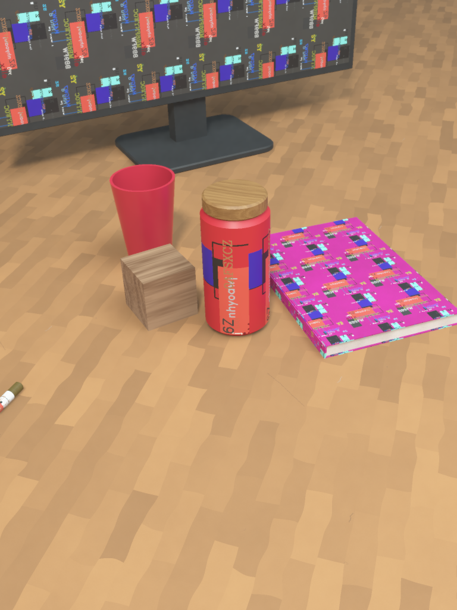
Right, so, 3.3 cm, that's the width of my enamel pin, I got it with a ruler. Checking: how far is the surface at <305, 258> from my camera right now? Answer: 80.5 cm
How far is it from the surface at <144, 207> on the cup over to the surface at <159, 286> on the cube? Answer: 11.4 cm
